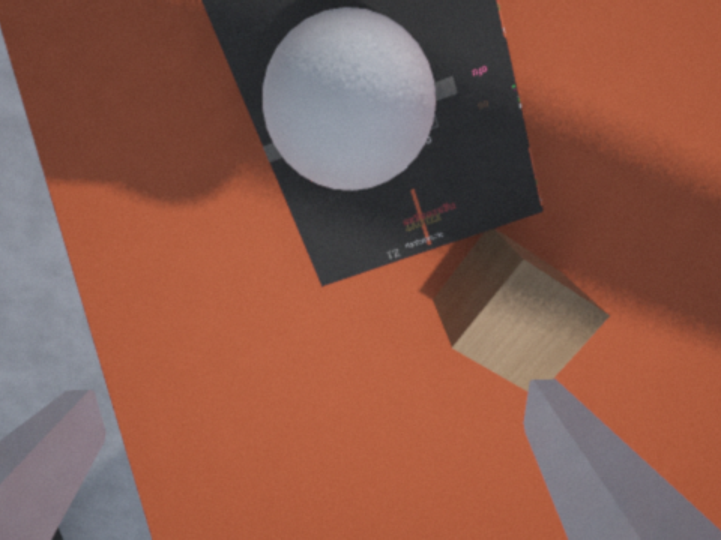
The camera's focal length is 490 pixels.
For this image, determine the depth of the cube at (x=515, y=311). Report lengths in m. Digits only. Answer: 0.224
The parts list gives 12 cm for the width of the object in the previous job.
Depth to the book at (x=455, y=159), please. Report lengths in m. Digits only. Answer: 0.235
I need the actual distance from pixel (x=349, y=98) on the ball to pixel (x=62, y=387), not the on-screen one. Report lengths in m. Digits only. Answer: 1.273
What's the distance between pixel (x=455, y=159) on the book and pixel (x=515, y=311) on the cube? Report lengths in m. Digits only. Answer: 0.077
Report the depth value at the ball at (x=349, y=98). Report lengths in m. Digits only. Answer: 0.16
